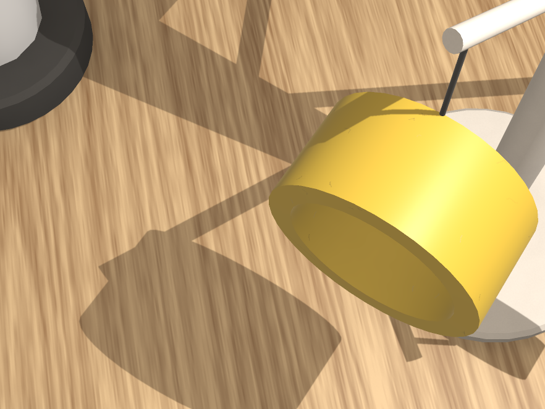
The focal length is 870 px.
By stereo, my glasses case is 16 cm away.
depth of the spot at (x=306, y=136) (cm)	59
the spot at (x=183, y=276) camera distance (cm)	55
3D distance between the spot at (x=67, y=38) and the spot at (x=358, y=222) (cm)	29
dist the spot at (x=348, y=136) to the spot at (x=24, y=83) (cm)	31
